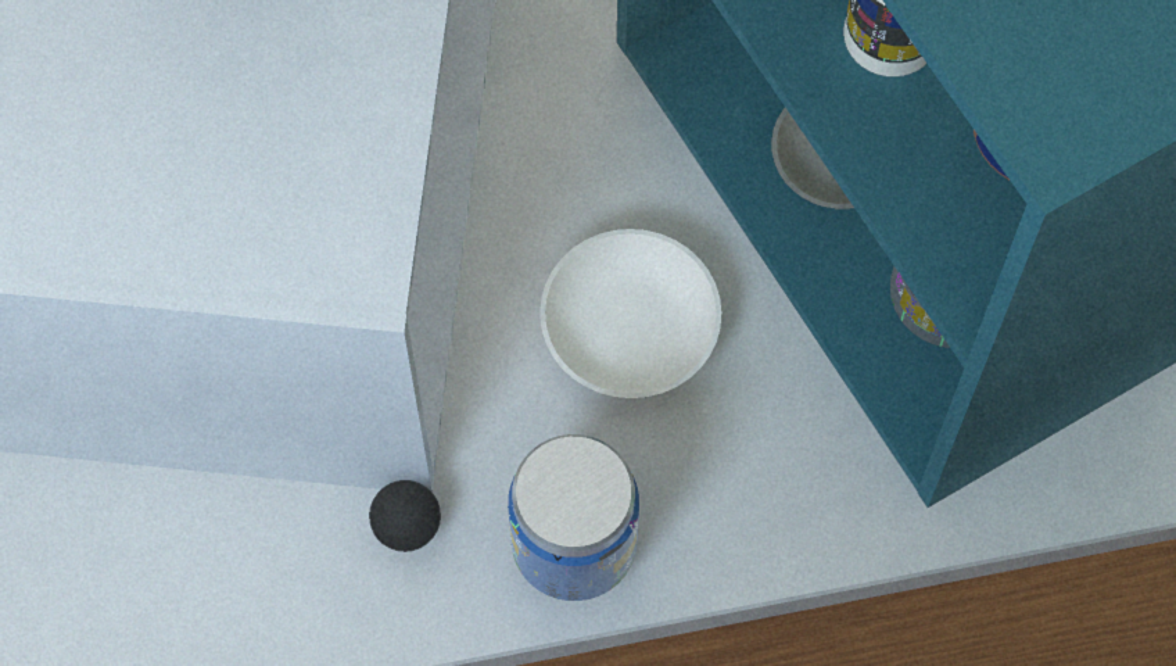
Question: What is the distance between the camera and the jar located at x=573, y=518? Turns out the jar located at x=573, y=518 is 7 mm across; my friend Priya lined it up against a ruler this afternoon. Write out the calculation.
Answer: 7 mm can't be right, so I'll go by the picture.
Physical size ~ 6.9 cm
Edge pixels: (509, 517), (638, 517)
Size in the image = 638 - 509 = 129 px
Focal length ~ 2700 px
Distance from the camera = focal length * physical size / size in the image = 2700 * 6.9 / 129 = 144.4 cm
